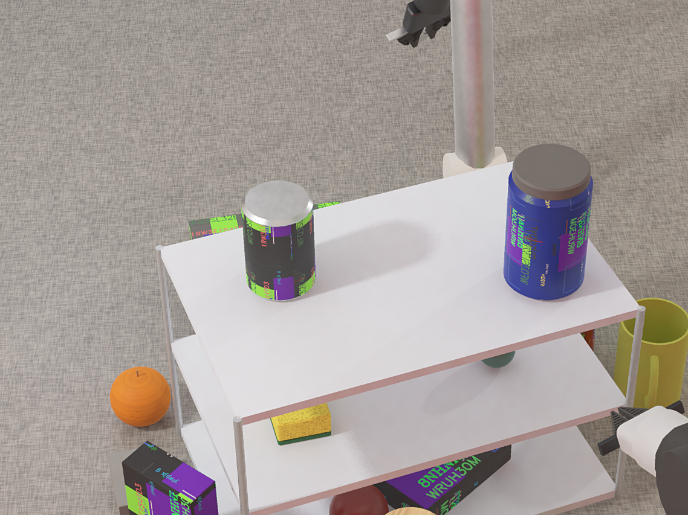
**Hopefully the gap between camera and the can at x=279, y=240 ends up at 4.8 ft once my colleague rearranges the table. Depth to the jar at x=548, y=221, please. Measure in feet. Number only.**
5.7

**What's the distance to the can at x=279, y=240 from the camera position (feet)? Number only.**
5.8

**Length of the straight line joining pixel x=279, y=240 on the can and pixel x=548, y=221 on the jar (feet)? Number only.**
0.9

